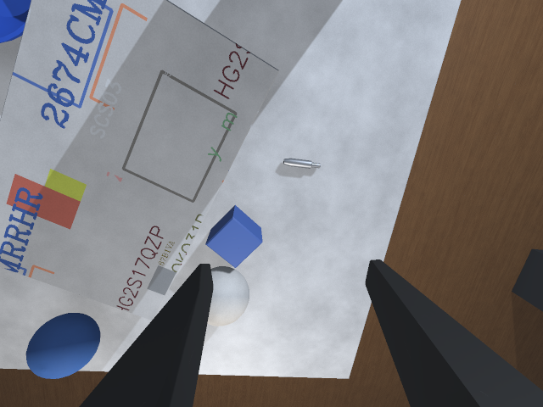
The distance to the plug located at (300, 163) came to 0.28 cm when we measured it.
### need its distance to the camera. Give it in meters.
It looks closer to 0.28 meters, so I'd double-check that 0.28 cm.

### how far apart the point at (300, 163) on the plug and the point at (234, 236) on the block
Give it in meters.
approx. 0.106 meters

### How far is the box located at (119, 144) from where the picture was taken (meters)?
approx. 0.178 meters

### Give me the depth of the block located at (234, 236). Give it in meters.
approx. 0.265 meters

